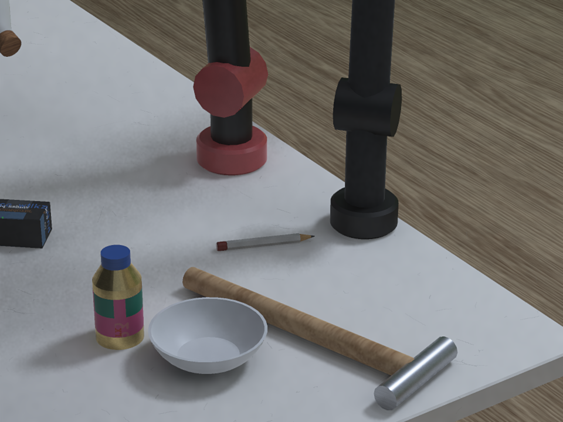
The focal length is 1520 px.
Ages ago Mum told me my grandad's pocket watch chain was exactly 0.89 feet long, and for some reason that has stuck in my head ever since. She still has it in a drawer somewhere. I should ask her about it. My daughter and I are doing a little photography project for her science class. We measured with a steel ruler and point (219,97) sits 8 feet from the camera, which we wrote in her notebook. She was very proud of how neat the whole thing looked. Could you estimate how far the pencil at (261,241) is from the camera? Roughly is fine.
7 feet.
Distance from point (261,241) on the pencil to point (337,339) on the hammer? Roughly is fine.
1 foot.
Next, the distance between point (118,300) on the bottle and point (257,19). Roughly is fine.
12 feet.
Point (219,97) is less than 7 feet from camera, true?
No.
